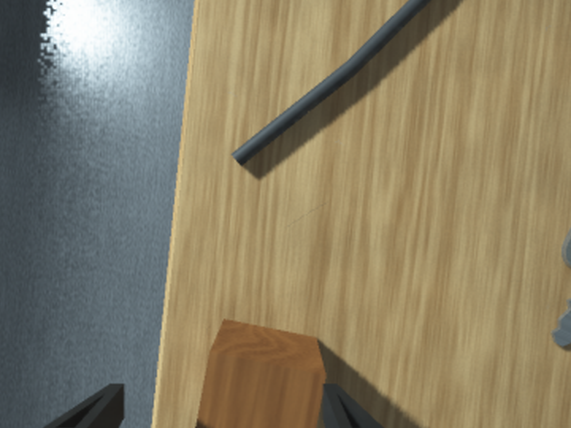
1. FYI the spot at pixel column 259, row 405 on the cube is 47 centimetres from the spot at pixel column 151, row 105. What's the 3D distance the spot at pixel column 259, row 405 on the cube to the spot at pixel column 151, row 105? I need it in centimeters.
47 centimetres.
